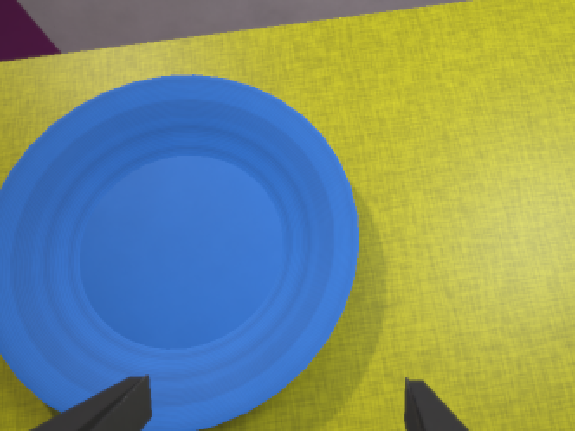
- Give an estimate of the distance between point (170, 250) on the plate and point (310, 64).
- ~16.1 cm
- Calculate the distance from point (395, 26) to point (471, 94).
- ~7.6 cm
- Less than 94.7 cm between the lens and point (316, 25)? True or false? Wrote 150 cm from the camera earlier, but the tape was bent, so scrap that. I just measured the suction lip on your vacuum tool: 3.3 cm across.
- true
